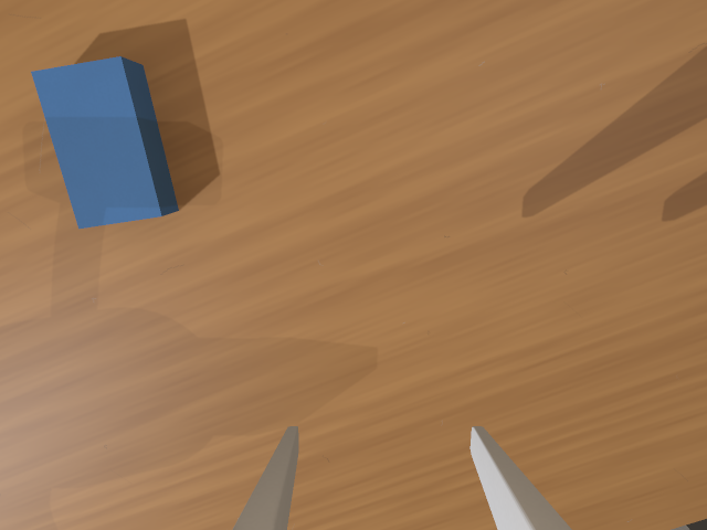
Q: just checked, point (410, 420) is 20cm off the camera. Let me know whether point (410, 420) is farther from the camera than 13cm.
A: Yes
